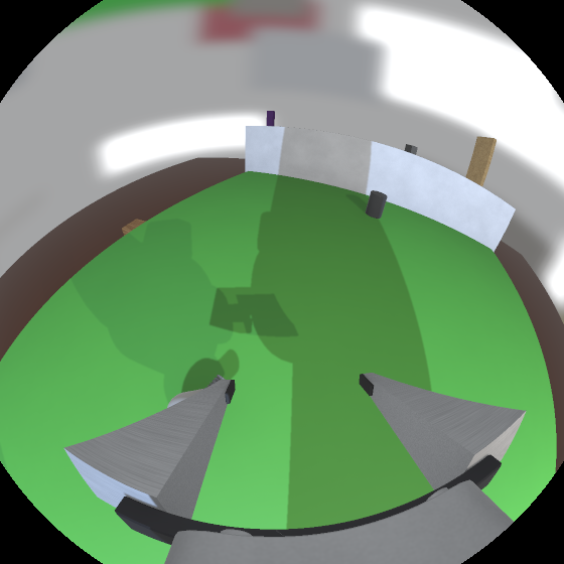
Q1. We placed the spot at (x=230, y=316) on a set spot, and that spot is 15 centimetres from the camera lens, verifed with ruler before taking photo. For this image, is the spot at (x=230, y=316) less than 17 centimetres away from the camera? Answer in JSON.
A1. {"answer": true}

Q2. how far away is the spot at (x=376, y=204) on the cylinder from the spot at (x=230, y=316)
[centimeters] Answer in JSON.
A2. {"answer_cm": 27.2}

